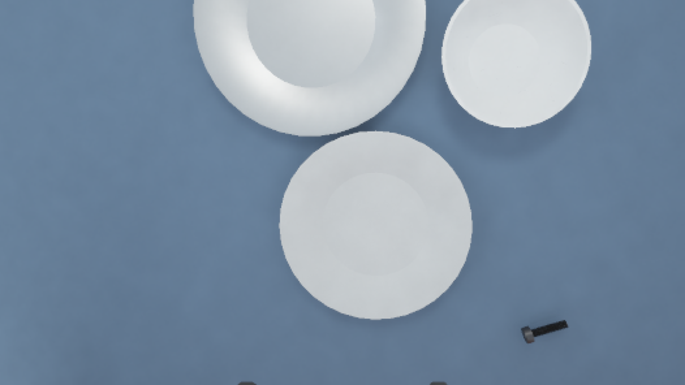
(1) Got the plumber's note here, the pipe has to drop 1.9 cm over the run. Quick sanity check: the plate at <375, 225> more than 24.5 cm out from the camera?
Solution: Yes.
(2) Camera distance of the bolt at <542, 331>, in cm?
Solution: 36.9 cm.
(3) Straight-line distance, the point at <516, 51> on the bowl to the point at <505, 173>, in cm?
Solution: 11 cm.
